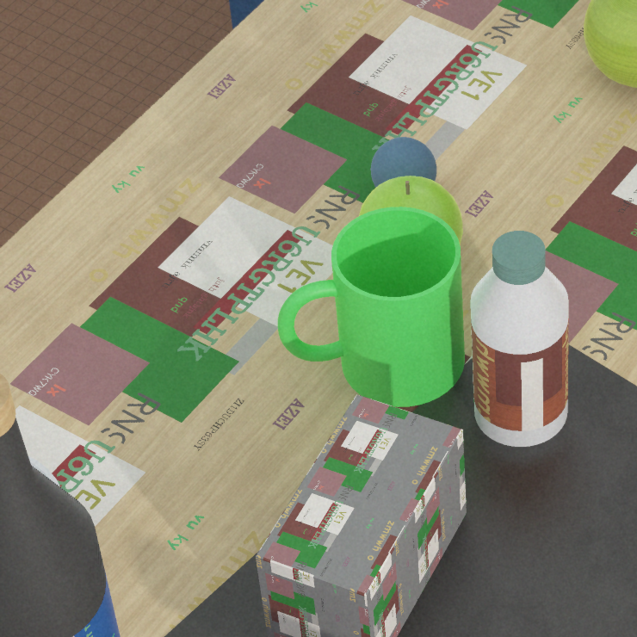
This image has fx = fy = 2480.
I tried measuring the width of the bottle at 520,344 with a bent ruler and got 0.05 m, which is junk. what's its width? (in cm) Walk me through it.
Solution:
Depth ≈ 143.0 cm
Edge pixels: (472, 338), (567, 338)
Apparent size = 567 − 472 = 95 px
True size = depth × apparent size ÷ focal length = 143.0 × 95 ÷ 2480 = 5.5 cm
